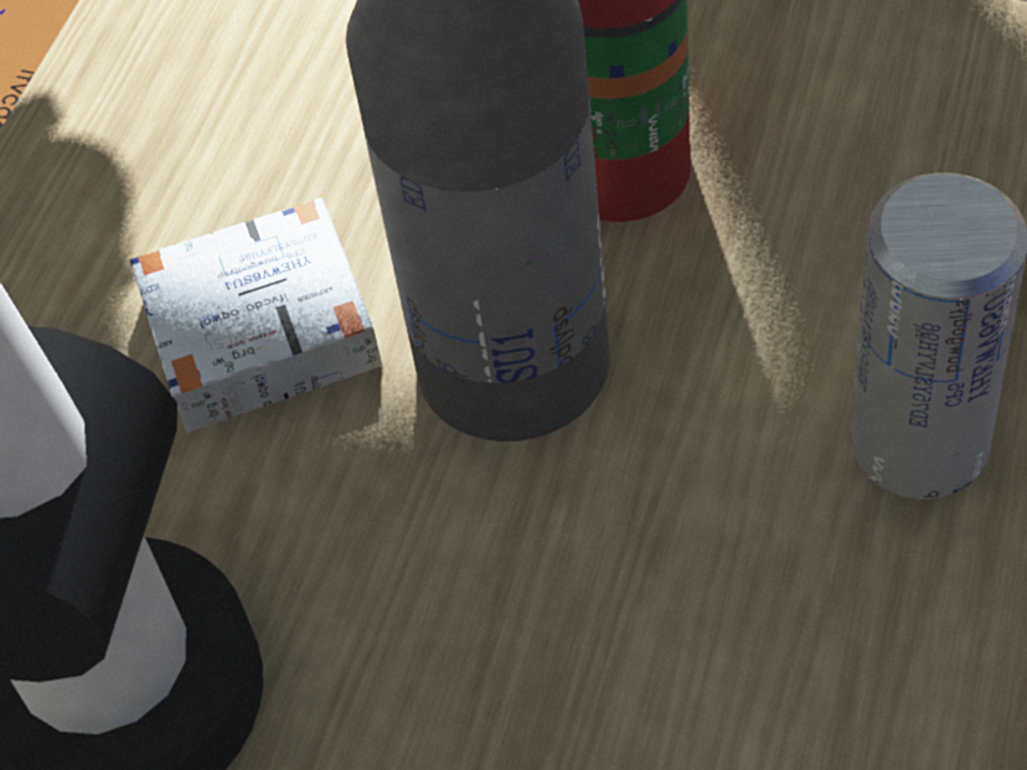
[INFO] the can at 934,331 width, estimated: 5.1 centimetres.
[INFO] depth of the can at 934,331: 66 centimetres.
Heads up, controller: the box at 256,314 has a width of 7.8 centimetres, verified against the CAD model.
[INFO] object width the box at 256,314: 7.8 centimetres.
